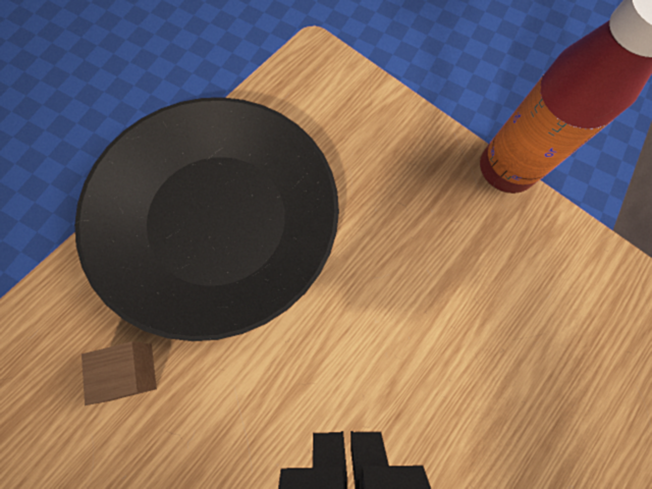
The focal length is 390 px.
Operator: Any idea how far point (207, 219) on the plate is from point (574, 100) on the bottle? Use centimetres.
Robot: ~23 centimetres
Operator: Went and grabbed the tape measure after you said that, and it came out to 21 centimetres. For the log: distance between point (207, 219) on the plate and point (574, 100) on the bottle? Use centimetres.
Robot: 21 centimetres
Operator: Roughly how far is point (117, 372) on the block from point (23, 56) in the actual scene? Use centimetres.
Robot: 25 centimetres
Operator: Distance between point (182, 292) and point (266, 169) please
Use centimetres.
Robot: I get 10 centimetres.
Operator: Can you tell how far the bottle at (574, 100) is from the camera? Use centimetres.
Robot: 18 centimetres.
